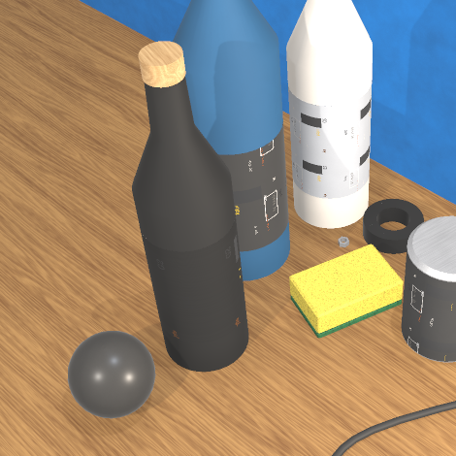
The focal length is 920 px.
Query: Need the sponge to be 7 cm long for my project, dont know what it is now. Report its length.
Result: 9.3 cm.
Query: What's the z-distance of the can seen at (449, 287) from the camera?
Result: 72.3 cm.
